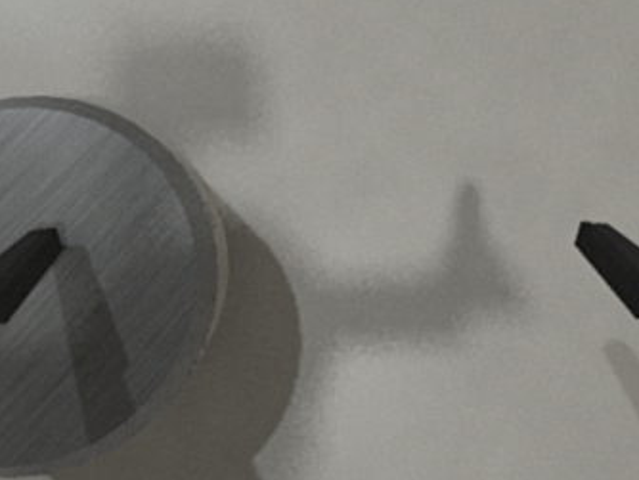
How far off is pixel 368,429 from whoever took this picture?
14.9 centimetres
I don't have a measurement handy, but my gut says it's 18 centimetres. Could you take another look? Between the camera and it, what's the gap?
14.9 centimetres
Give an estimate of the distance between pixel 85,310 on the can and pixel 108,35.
8.5 centimetres
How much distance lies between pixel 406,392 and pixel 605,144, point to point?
10 centimetres
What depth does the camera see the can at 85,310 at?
10.6 centimetres
